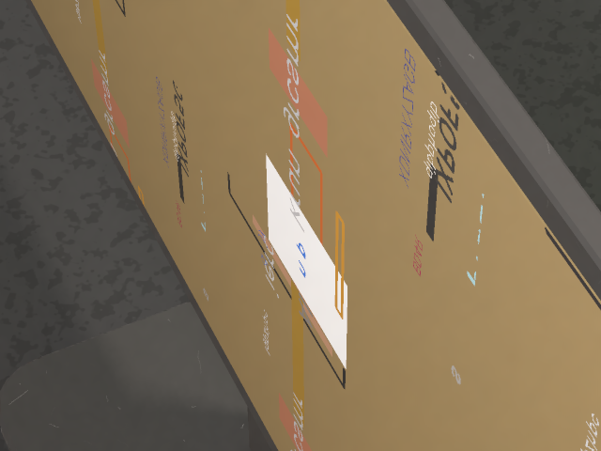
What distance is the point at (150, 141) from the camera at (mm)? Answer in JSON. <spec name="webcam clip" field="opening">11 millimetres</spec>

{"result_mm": 749}

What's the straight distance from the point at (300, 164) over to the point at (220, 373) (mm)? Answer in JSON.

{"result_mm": 288}

